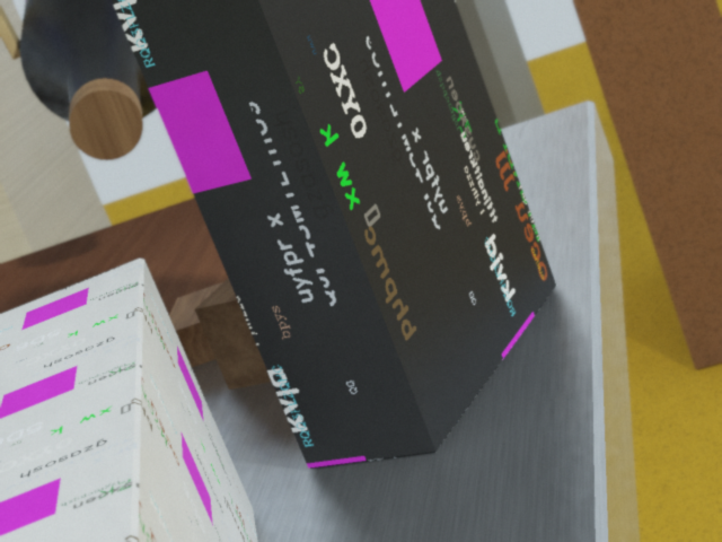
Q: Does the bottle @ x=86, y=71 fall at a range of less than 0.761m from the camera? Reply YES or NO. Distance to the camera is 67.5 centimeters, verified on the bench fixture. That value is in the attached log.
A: YES
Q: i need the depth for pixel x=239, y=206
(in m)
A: 0.374m
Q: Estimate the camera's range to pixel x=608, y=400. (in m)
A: 0.389m
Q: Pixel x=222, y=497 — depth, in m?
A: 0.335m
